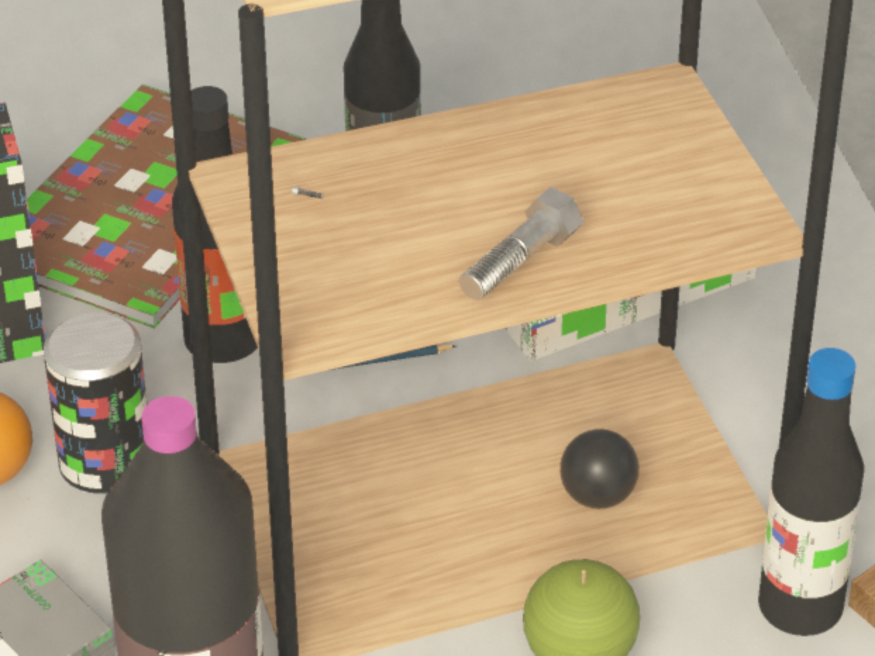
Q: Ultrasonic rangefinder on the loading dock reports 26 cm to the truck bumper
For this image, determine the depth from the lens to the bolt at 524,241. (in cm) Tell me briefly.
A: Close to 161 cm.
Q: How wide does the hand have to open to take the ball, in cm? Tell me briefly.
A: Maybe 6 cm.
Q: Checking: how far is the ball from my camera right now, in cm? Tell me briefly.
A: 180 cm or so.
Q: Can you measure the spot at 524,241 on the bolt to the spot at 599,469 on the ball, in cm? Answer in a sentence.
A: My estimate is 26 cm.
